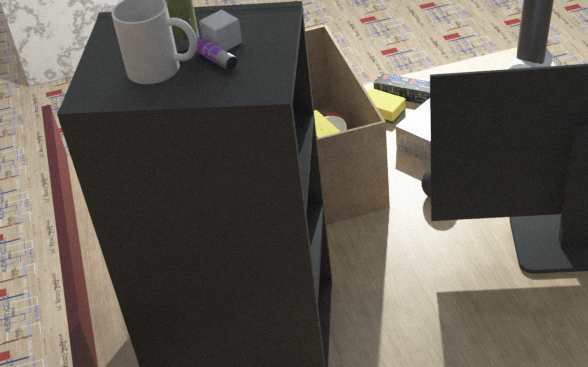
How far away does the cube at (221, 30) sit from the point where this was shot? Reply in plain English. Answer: Maybe 1.31 m.
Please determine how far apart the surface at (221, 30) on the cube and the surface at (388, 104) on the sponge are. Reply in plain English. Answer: About 0.9 m apart.
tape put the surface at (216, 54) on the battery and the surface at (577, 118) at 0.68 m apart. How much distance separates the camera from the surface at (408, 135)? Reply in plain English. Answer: 2.03 m from the camera.
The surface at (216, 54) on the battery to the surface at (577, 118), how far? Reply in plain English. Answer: I get 0.68 m.
